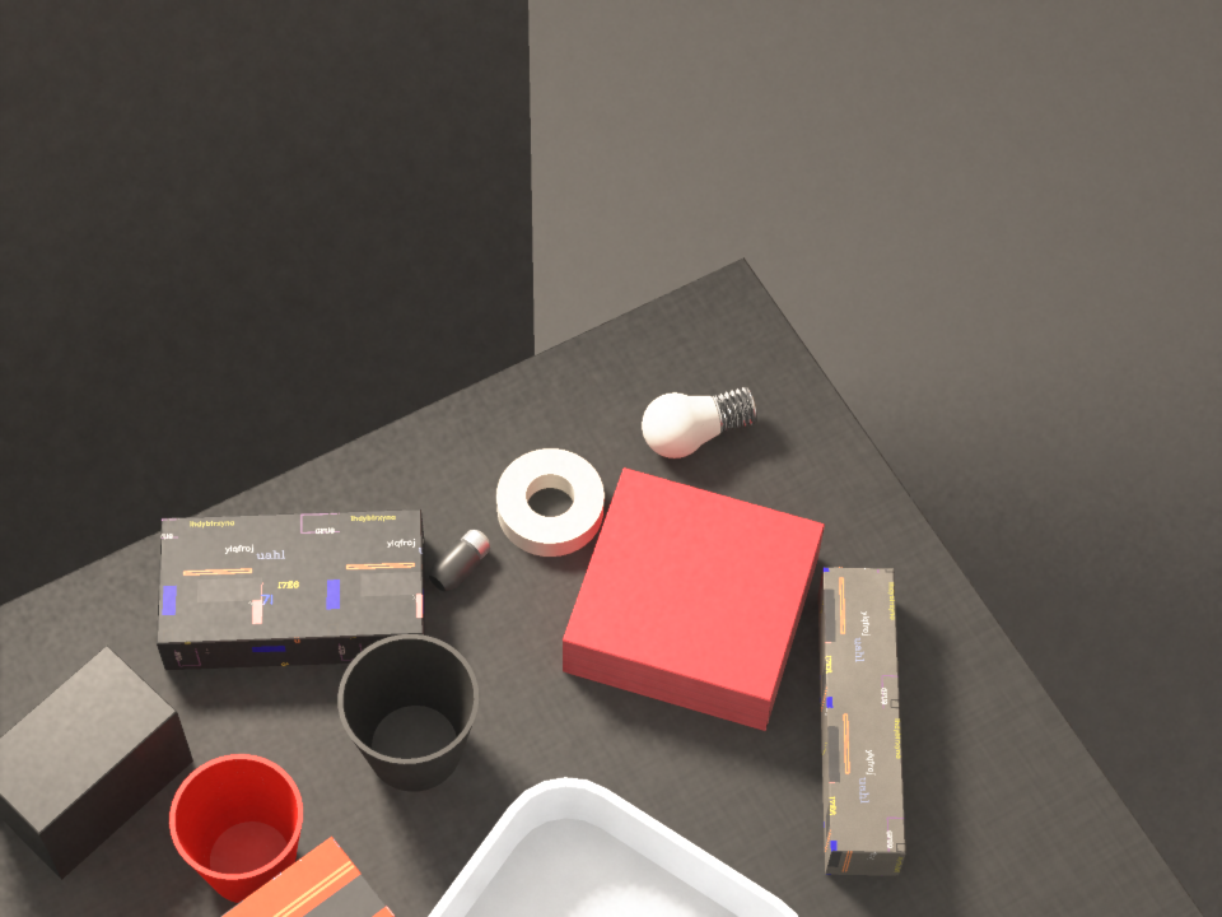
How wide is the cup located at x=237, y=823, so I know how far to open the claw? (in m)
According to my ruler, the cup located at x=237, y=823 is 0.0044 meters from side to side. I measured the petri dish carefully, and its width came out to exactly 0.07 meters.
That 0.0044 meters doesn't fit this picture. I'd estimate 0.08 meters.

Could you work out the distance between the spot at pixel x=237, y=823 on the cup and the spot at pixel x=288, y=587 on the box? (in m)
About 0.15 meters, straight-line.

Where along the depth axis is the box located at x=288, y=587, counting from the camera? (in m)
It's roughly 1.58 meters from the lens.

